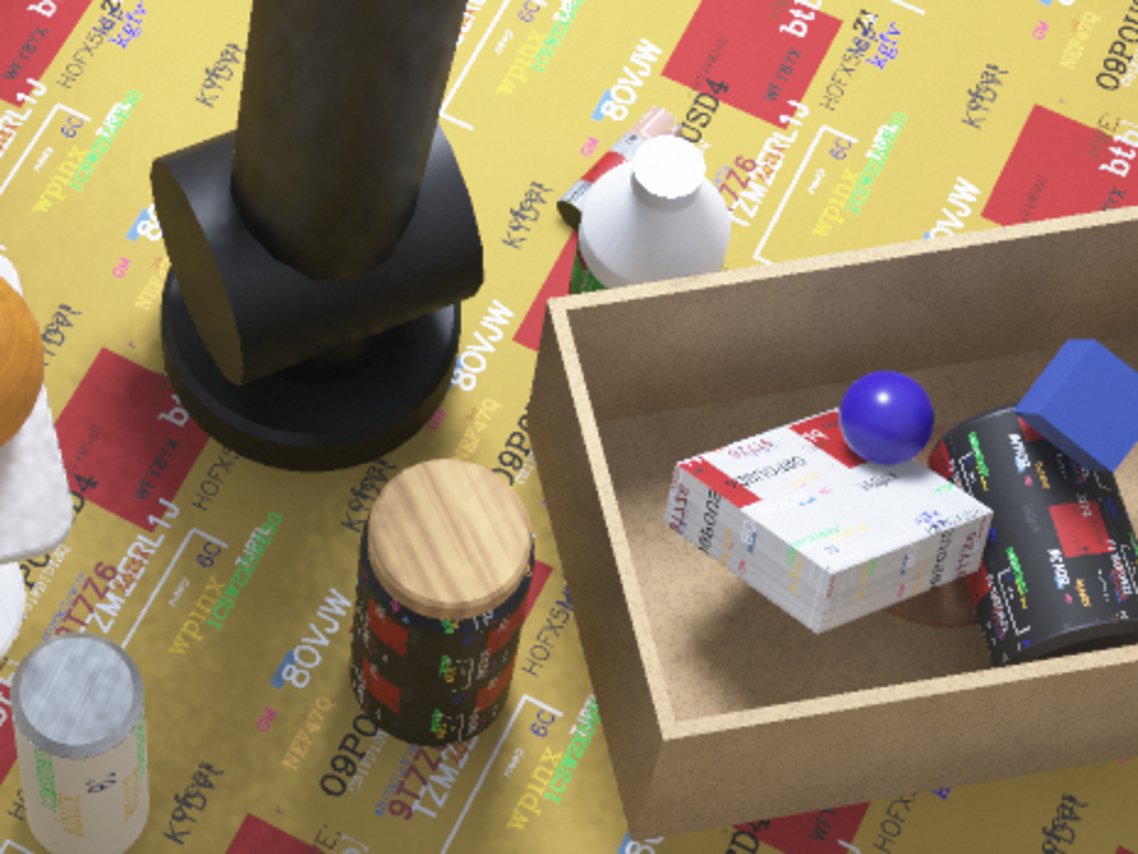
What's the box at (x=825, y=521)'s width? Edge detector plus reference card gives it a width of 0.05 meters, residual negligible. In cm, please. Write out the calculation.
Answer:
True size ≈ 5.0 cm (from the question)
Answer: 5.0 cm
